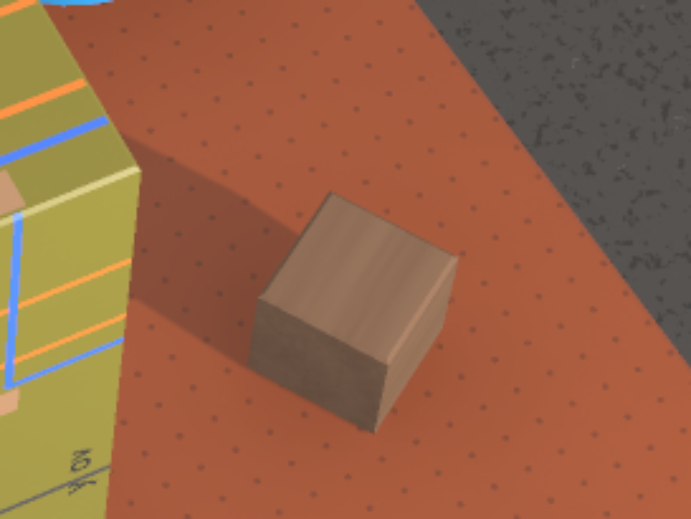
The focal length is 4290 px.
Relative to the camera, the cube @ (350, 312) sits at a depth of 86 centimeters.
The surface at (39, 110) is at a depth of 69 centimeters.
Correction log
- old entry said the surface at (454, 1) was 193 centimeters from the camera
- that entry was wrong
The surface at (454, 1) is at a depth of 176 centimeters.
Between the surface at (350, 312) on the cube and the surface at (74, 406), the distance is 12 centimeters.
